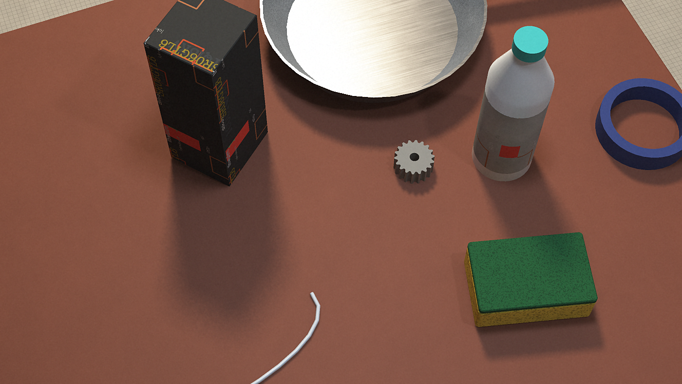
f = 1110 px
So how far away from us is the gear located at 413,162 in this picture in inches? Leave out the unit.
43.4
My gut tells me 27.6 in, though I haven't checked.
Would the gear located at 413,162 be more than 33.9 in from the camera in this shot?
Yep
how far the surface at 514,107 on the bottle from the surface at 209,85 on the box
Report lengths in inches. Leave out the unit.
10.8
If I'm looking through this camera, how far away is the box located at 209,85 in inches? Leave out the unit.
37.8
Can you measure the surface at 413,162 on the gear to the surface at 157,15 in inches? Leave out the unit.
13.3
